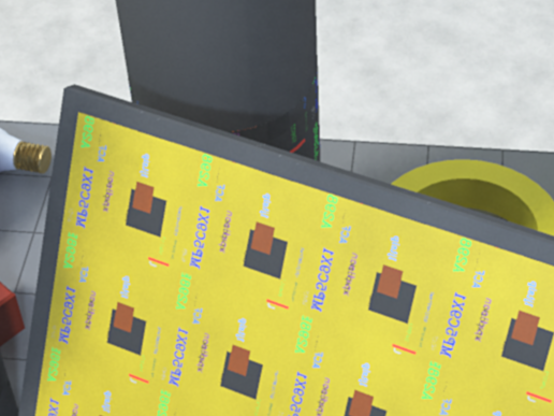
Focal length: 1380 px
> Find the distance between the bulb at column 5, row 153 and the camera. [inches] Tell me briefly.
The bulb at column 5, row 153 sits about 31.4 inches away.
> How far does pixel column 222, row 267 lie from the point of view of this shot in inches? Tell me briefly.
Roughly 22.7 inches from the viewpoint.
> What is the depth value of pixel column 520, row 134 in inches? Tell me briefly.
It's roughly 81.4 inches from the lens.
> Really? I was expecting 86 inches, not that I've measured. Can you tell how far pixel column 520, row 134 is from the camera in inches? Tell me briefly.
Estimated at 81.4 inches.
